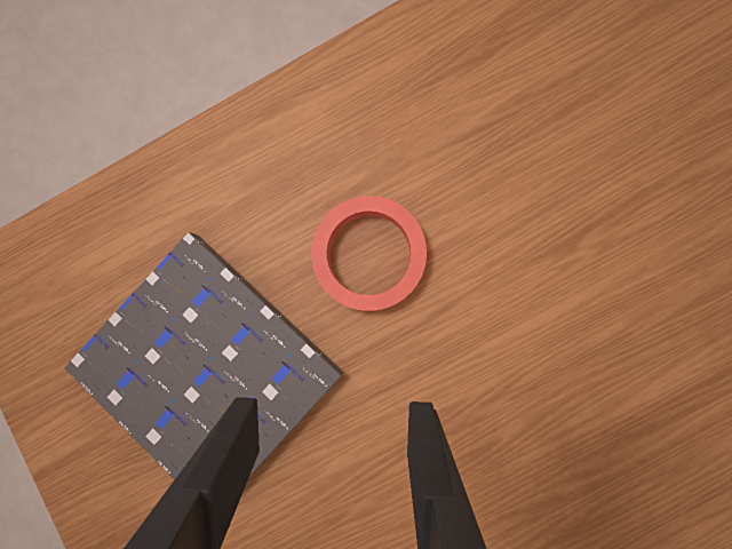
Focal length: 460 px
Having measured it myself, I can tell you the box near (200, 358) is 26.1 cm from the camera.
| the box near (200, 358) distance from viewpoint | 26.1 cm |
